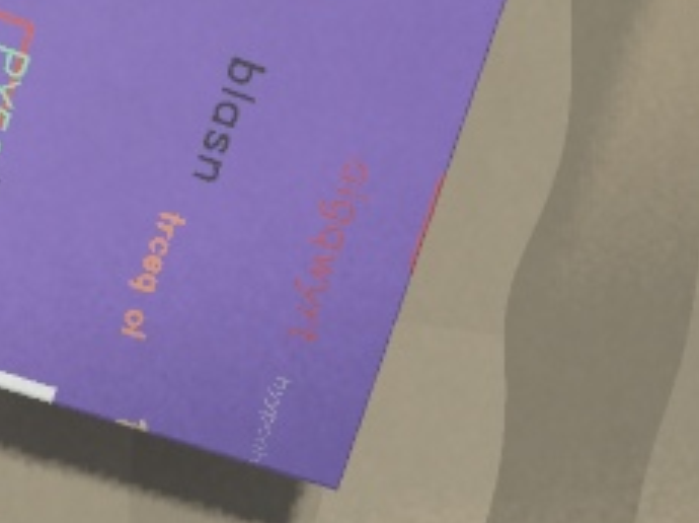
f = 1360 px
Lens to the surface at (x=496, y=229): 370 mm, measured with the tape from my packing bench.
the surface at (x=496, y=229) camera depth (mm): 370
